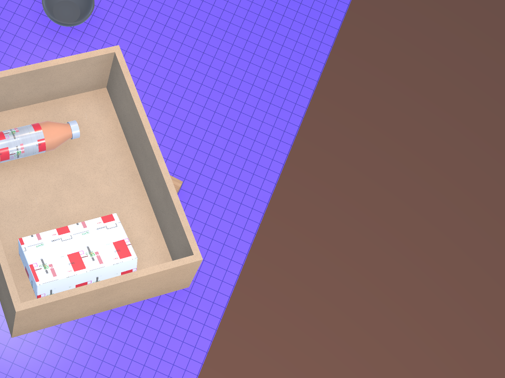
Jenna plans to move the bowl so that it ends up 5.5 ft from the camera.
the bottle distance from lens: 6.5 ft.
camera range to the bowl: 7.2 ft.
